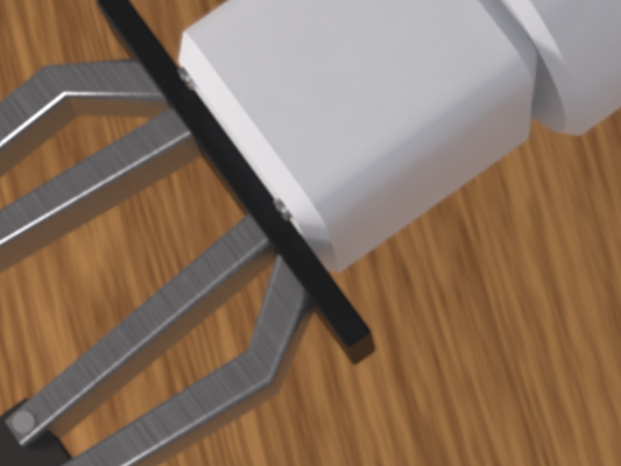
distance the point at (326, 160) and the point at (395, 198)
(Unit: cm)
about 2.4 cm
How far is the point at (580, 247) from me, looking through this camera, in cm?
about 72.1 cm
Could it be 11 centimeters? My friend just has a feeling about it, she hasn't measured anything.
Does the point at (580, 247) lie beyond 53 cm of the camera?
yes
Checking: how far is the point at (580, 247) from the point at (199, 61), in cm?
about 30.2 cm
